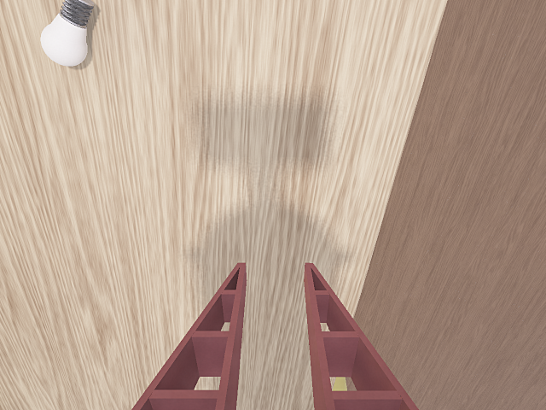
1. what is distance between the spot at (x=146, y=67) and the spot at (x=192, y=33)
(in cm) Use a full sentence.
In the real scene, the spot at (x=146, y=67) and the spot at (x=192, y=33) are separated by 3.7 centimetres, point to point.
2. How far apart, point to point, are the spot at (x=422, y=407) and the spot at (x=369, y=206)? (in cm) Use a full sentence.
The direct distance between the spot at (x=422, y=407) and the spot at (x=369, y=206) works out to 206.4 centimetres.
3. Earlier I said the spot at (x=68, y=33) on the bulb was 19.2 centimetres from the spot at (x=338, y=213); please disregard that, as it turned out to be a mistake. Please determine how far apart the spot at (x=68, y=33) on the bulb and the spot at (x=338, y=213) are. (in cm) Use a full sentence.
Measured in 3D, the distance from the spot at (x=68, y=33) on the bulb to the spot at (x=338, y=213) is 20.2 centimetres.
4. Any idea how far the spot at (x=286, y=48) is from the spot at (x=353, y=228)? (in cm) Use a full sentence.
From the spot at (x=286, y=48) to the spot at (x=353, y=228) it is 13.8 centimetres.
